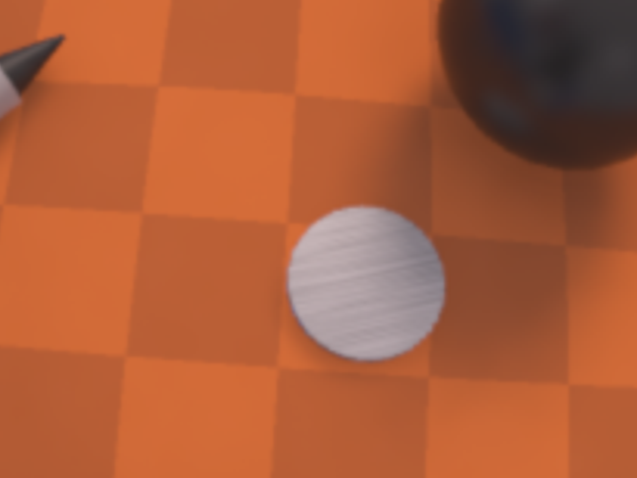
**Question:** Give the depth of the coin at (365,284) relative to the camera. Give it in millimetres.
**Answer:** About 119 mm from the camera.

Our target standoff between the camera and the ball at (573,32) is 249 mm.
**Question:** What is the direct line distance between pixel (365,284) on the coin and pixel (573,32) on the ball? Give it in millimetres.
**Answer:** That's roughly 46 mm.

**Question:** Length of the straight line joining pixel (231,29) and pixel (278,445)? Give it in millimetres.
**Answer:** Straight line: 67 mm.

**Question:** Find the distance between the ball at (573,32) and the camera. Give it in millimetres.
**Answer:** It's 96 mm away.

